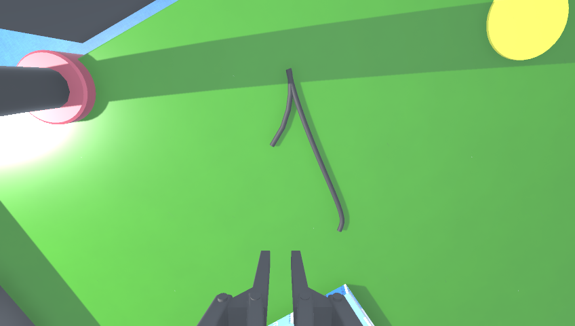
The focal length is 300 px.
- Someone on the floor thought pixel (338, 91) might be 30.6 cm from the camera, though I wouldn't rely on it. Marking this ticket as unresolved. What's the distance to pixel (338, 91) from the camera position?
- 39.5 cm
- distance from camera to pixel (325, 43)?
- 38 cm
